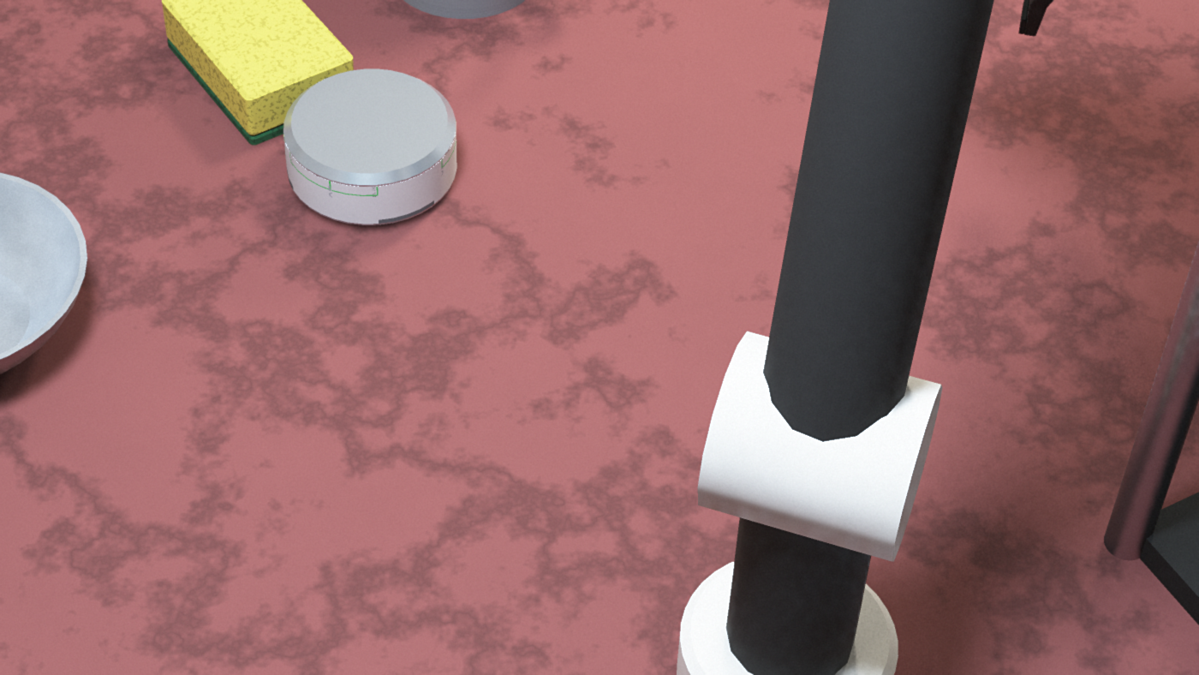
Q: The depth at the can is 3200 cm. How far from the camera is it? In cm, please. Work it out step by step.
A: 3200 cm can't be right, so I'll go by the picture.
Real size ≈ 8.3 cm
Edges: (284, 146), (456, 146)
Size in pixels = 456 − 284 = 172 px
Focal length ≈ 2260 px
Distance from the camera = focal length × real size ÷ size in pixels = 2260 × 8.3 ÷ 172 = 109.1 cm
